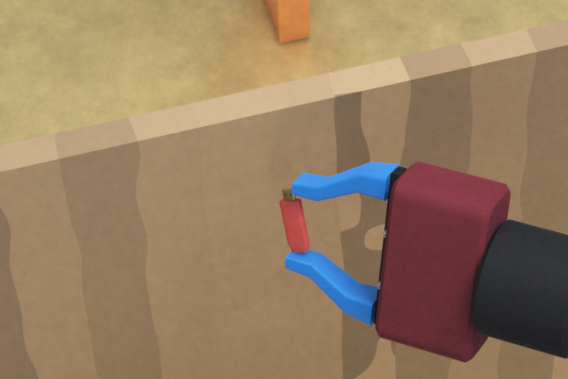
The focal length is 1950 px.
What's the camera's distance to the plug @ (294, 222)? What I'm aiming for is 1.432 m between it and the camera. about 1.166 m
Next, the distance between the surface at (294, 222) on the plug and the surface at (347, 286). about 0.049 m
